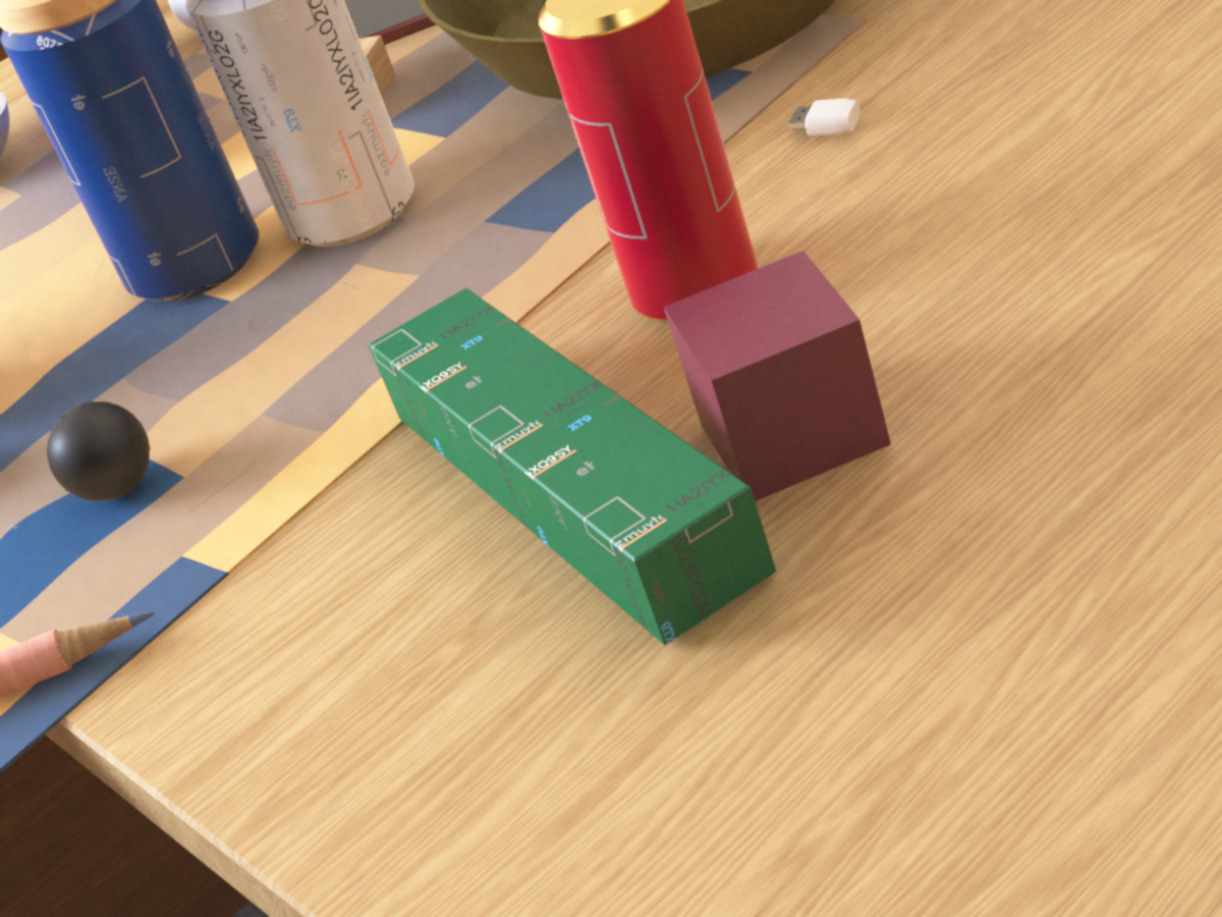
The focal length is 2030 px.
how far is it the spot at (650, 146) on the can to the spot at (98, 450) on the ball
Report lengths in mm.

Approx. 244 mm

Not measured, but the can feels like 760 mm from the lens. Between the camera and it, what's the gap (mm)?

Approx. 751 mm

